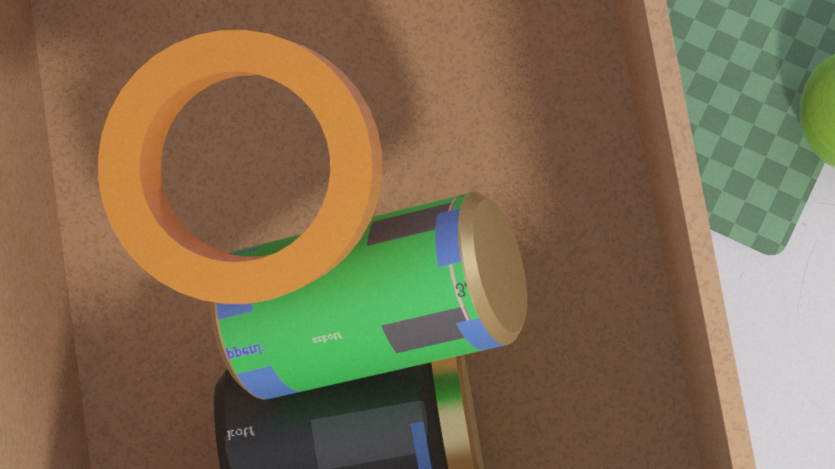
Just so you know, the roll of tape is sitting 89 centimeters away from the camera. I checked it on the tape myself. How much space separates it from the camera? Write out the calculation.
Distance = 89.0 cm (from the question)
So the depth is 89.0 cm.
